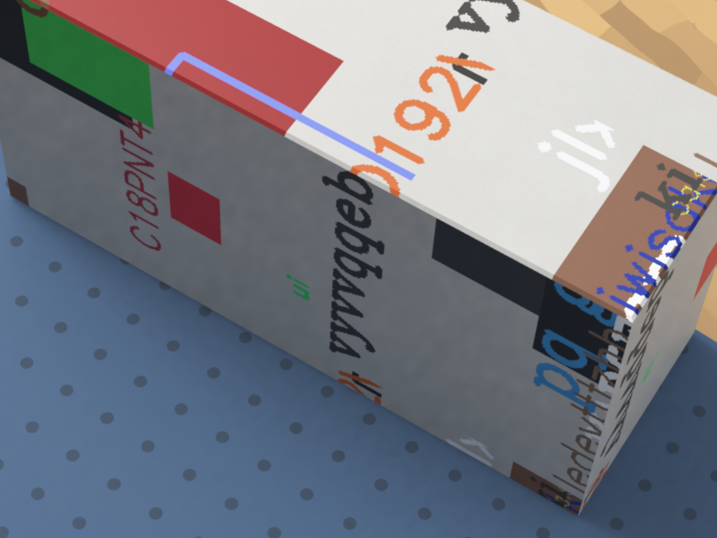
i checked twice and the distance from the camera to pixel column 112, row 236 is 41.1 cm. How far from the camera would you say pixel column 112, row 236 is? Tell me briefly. From what you told me, 41.1 cm.
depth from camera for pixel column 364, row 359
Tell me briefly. 39 cm.
